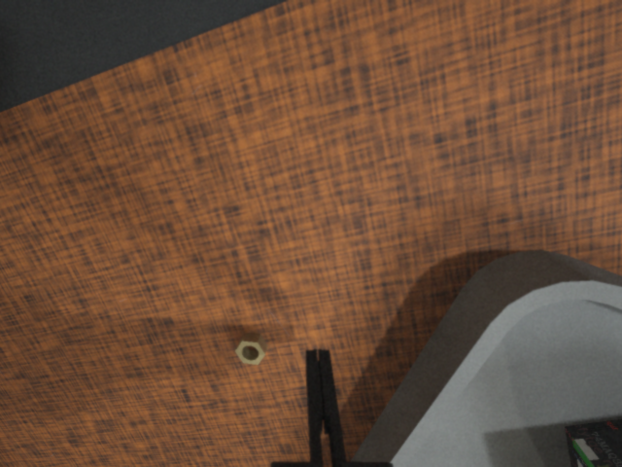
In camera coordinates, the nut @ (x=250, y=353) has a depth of 15.3 cm.
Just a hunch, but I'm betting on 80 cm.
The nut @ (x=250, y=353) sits 15.3 cm from the camera.
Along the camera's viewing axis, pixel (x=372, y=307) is 14.2 cm out.
